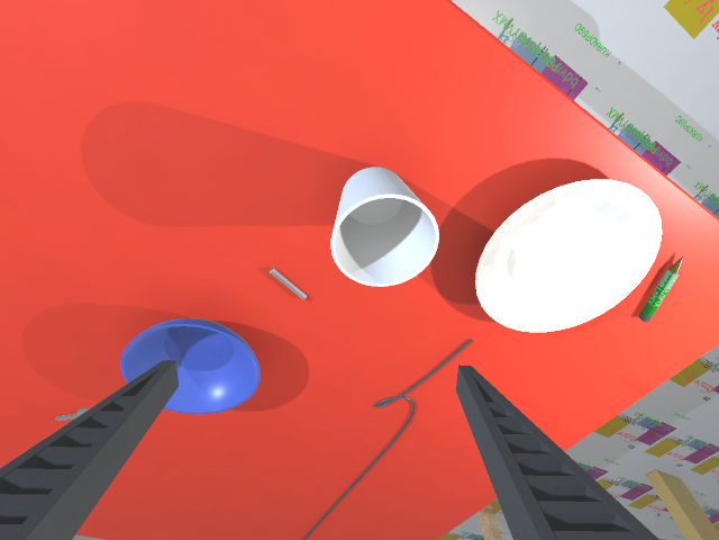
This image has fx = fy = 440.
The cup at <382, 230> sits 0.391m from the camera.
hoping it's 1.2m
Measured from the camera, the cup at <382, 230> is 0.391m away.
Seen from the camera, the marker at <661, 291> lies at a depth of 0.472m.
